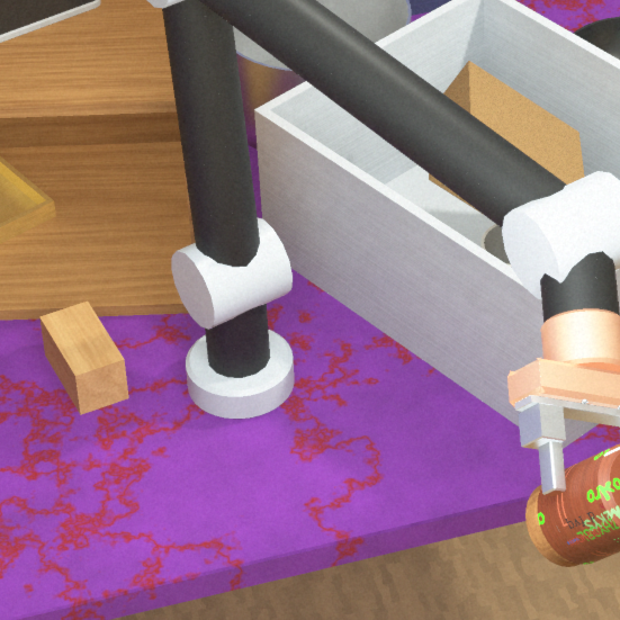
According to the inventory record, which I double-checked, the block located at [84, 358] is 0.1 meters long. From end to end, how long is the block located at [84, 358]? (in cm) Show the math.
True span = 10.0 cm (as stated)
Answer: 10.0 cm
